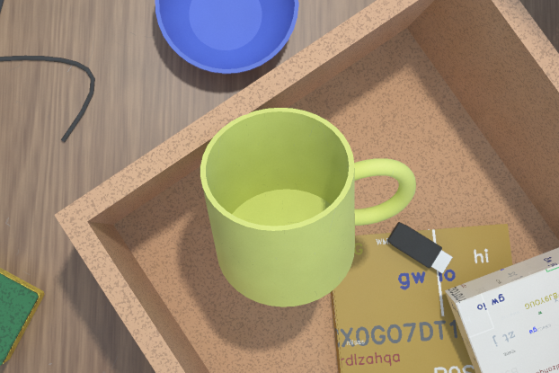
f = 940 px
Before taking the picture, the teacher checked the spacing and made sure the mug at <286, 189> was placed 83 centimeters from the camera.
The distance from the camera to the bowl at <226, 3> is 99.8 centimeters.
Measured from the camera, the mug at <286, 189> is 83 centimeters away.
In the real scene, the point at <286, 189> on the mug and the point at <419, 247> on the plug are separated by 18.5 centimeters, point to point.
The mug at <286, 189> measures 14.9 centimeters across.
